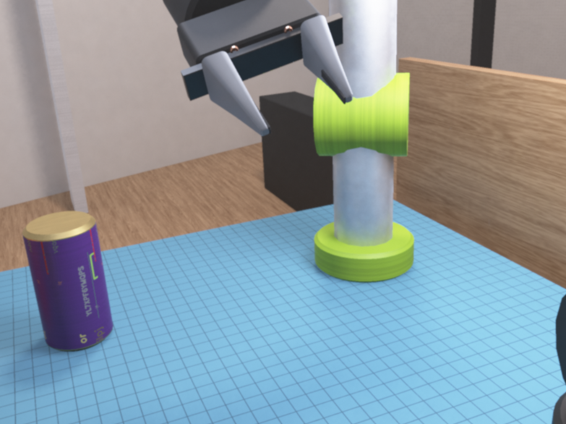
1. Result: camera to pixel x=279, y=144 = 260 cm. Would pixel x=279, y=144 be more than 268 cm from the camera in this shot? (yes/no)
no
